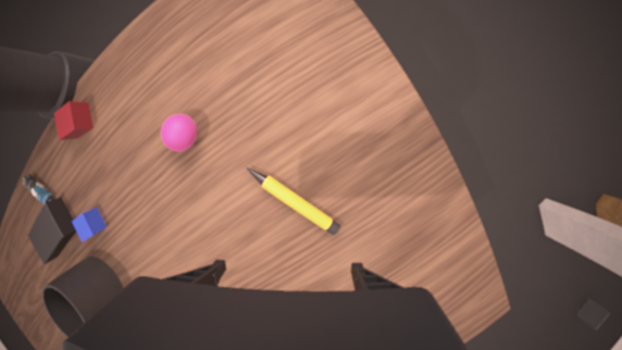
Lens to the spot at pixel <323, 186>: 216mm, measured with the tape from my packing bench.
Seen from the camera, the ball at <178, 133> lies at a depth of 181mm.
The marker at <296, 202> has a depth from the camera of 207mm.
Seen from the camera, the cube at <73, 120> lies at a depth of 177mm.
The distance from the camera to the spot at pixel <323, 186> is 216mm.
